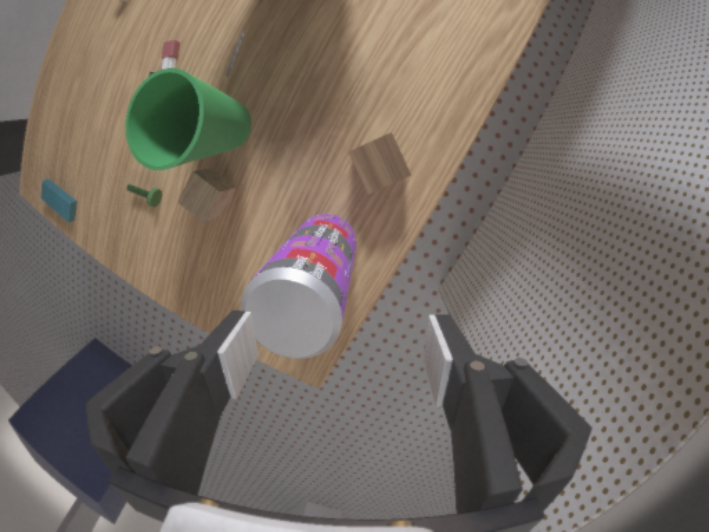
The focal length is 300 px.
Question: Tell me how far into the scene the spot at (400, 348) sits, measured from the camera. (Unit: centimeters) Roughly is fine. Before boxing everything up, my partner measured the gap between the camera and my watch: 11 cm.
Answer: Around 104 cm.

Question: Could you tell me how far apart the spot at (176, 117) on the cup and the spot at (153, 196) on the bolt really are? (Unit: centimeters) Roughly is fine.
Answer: Around 9 cm.

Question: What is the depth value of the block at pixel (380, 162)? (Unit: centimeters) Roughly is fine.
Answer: Around 21 cm.

